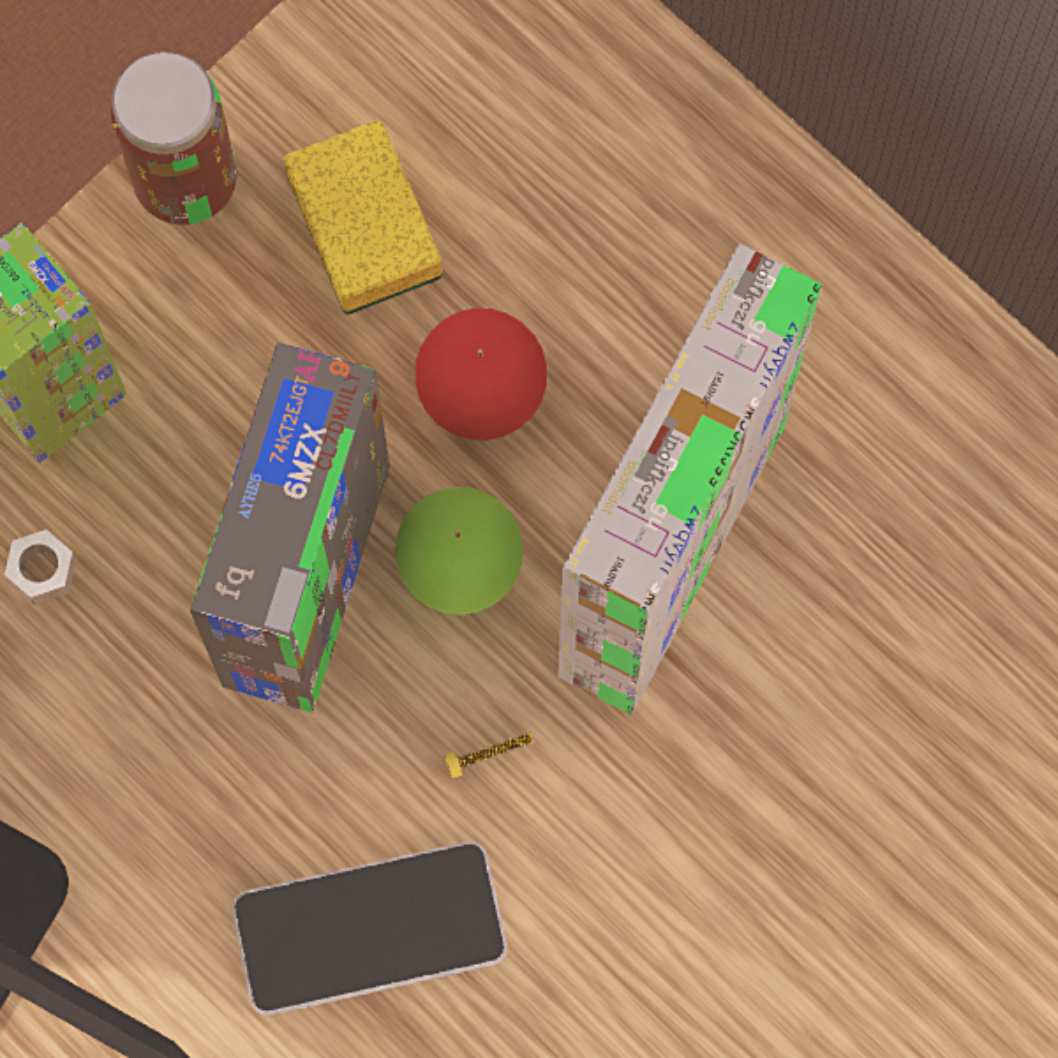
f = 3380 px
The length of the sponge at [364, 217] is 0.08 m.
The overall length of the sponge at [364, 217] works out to 0.08 m.
